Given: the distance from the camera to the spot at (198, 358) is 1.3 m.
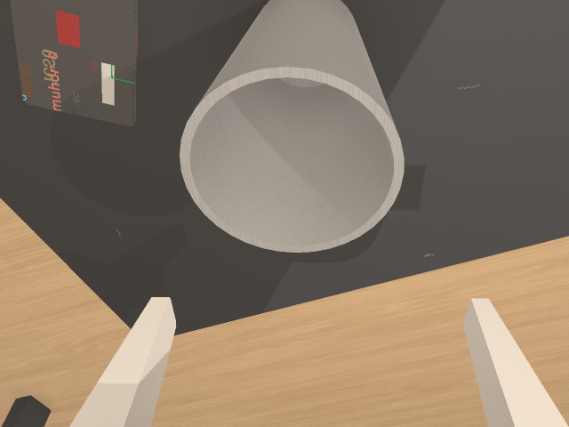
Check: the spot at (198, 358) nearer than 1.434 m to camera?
Yes.
